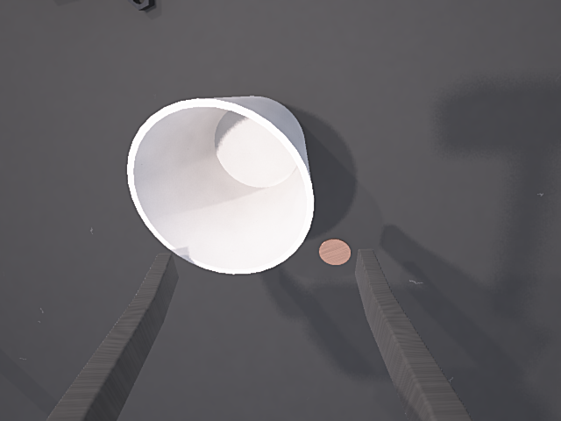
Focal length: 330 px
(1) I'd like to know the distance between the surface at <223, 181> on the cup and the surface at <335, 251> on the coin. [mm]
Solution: 97
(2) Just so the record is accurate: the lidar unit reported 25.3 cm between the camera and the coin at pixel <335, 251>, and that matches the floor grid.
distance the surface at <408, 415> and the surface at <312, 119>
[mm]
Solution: 160
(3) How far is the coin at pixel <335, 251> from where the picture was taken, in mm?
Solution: 253
